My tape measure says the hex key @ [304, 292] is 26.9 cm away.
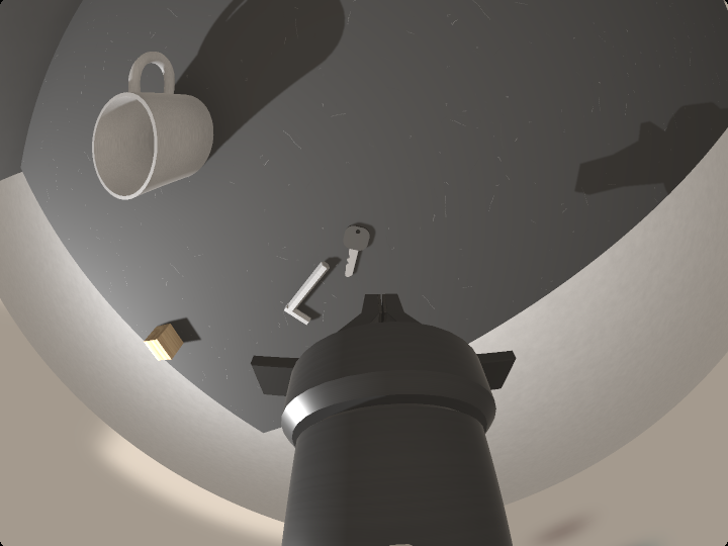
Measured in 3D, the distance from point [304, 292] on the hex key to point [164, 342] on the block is 21.6 cm.
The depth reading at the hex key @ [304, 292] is 26.9 cm.
